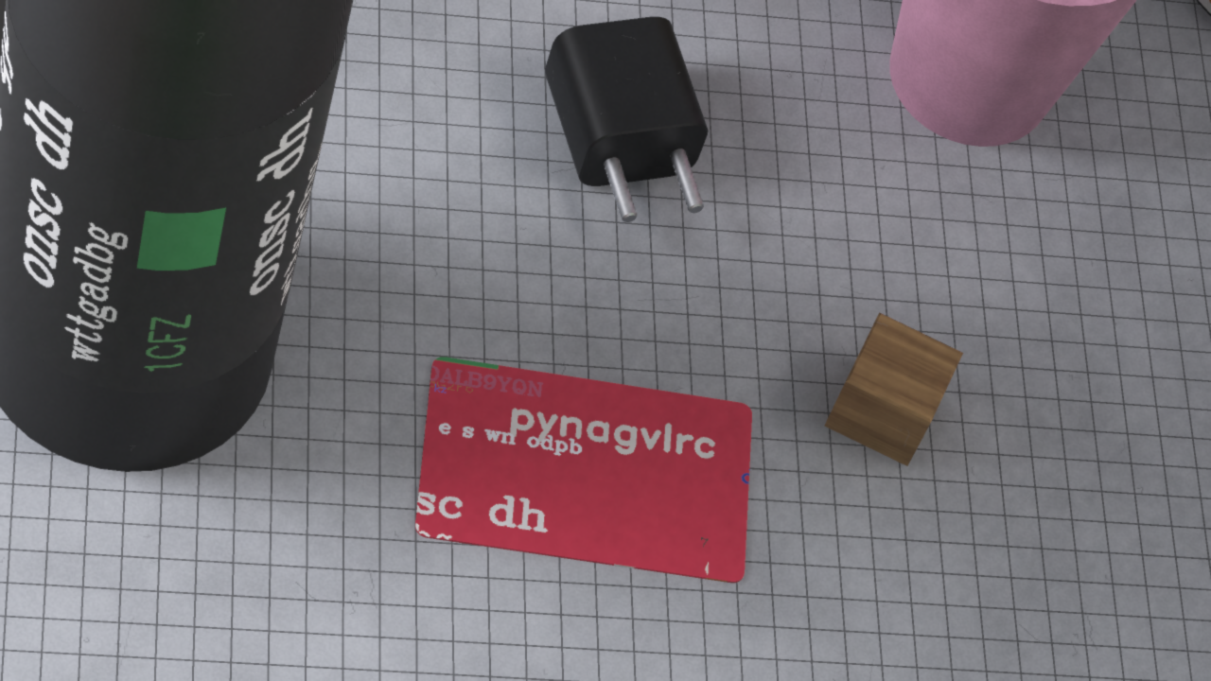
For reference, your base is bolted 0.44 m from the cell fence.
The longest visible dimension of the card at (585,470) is 0.09 m.
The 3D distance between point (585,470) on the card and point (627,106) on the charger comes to 0.1 m.
